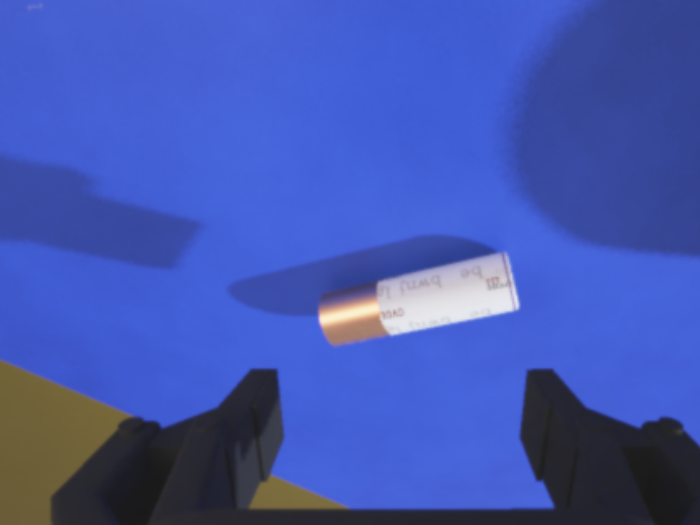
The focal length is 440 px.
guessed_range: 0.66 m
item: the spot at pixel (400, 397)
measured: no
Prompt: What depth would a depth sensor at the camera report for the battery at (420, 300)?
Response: 0.149 m

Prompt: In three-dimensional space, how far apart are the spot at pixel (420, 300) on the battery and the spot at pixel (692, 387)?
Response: 0.148 m

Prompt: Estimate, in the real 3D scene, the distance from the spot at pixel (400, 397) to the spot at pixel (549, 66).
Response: 0.156 m

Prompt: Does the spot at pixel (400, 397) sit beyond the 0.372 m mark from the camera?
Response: No

